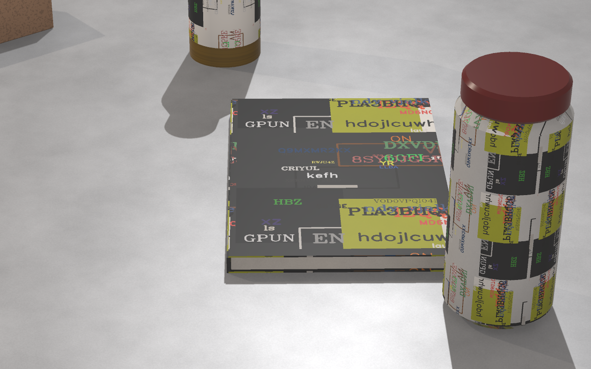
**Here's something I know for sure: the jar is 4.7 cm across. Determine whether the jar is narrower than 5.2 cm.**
yes

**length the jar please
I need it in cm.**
11.6 cm

